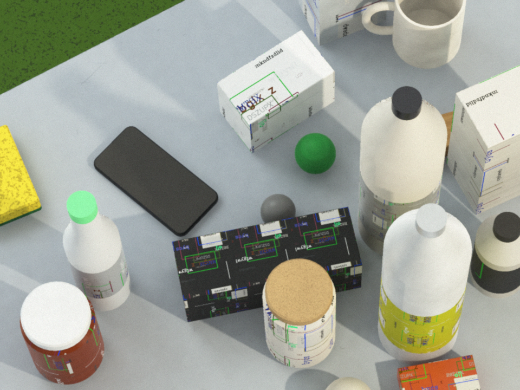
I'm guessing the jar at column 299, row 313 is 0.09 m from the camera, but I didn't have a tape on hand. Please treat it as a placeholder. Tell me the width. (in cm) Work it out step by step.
Depth: about 209.1 cm
Edges: (264, 313), (335, 313)
Span in pixels = 335 - 264 = 71 px
Focal length: about 2010 px
True span = depth * span in pixels / focal length = 209.1 * 71 / 2010 = 7.4 cm
